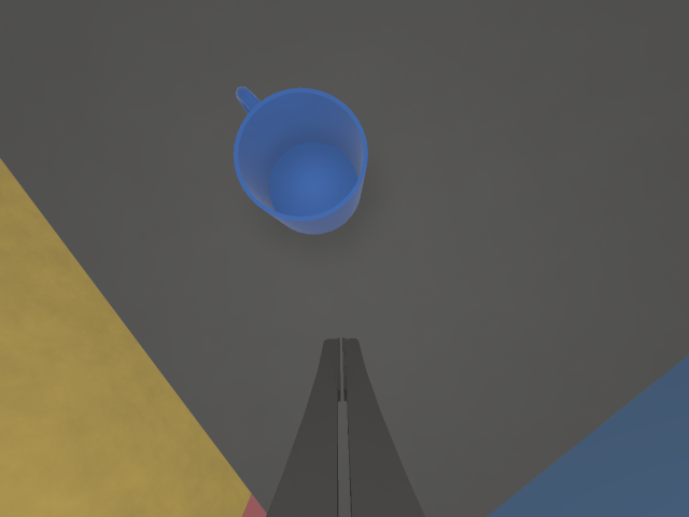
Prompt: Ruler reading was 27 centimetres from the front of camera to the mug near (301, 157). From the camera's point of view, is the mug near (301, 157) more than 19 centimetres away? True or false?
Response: true

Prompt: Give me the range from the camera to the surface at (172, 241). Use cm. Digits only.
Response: 27

